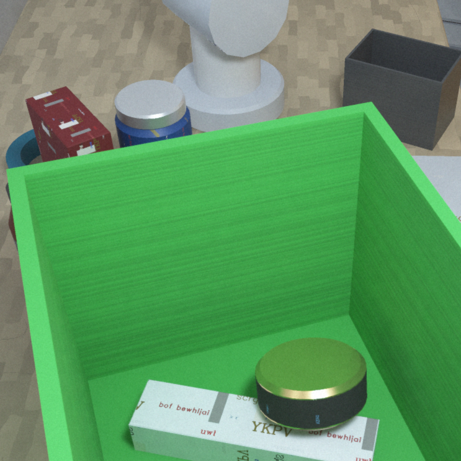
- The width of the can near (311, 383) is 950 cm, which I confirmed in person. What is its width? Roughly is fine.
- Roughly 8 cm. The 950 cm figure must have the wrong number or unit.
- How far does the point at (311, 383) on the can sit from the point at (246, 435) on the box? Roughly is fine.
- 7 cm or so.
